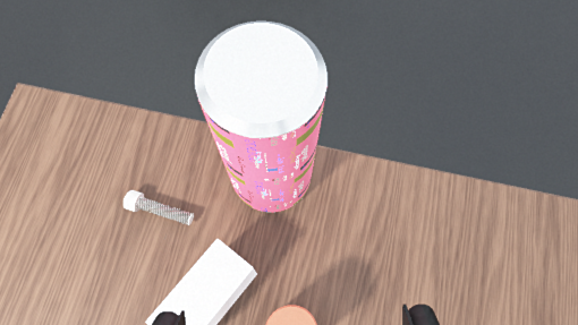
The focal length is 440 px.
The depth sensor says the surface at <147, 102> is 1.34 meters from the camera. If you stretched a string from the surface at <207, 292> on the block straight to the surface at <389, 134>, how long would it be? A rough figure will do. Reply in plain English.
1.09 meters
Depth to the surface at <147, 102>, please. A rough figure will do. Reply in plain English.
Based on your figure, 1.34 meters.
